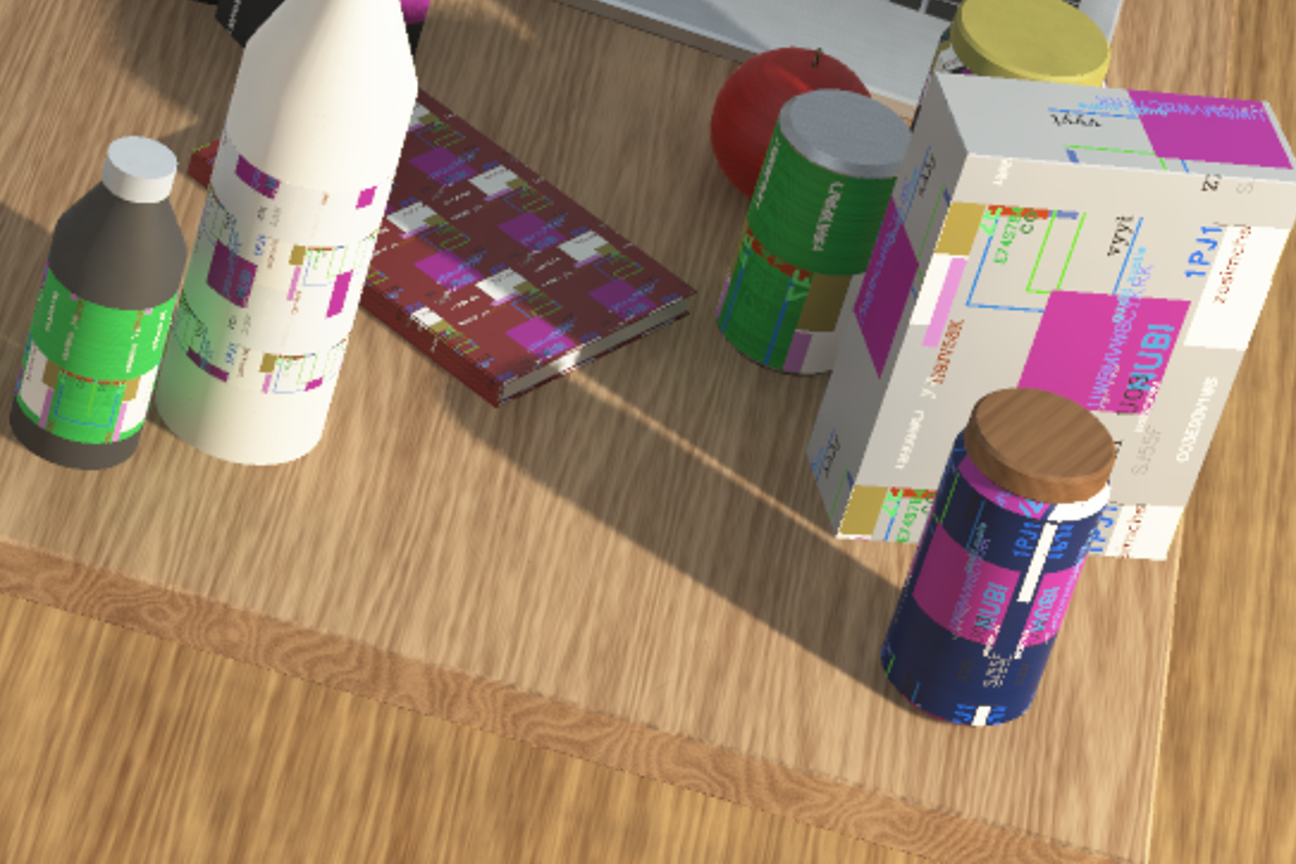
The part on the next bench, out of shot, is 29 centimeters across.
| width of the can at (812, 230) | 6 centimeters |
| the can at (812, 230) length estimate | 13 centimeters |
